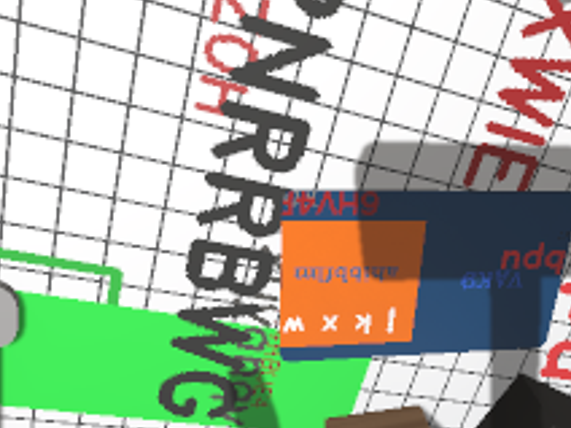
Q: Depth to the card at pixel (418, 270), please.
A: ~215 millimetres
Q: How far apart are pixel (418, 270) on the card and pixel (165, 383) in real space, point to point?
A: ~80 millimetres
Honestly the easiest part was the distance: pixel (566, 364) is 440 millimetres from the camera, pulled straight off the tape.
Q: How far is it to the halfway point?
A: 220 millimetres
